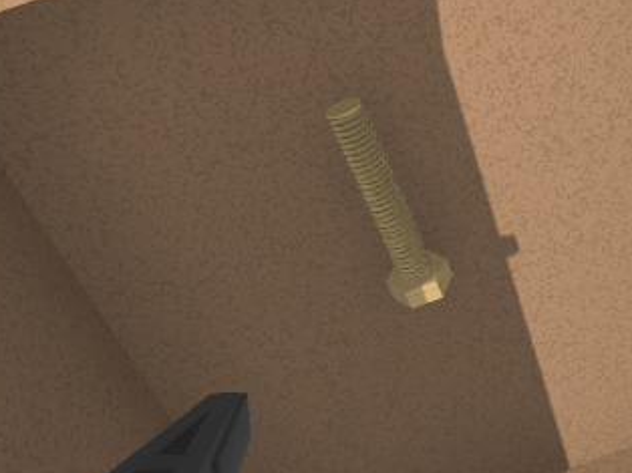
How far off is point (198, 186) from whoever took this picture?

0.203 m.

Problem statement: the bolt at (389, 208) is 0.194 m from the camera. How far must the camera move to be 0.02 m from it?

0.174 m.

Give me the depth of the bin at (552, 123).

0.196 m.

